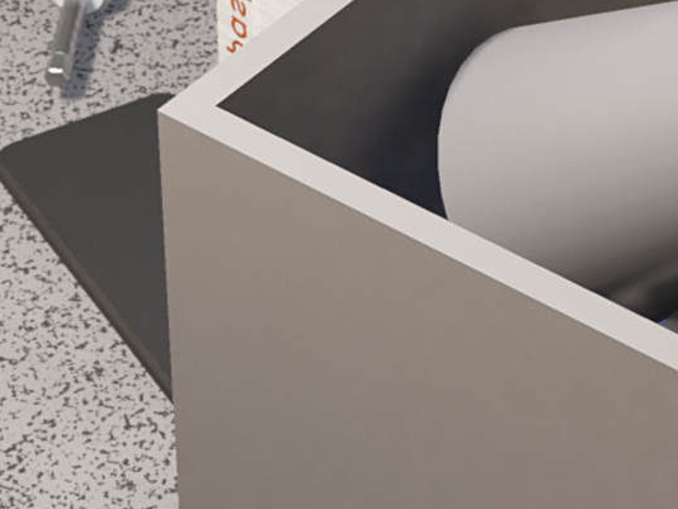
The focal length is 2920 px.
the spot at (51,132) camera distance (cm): 105
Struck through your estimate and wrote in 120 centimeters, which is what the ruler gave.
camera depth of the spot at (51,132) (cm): 120
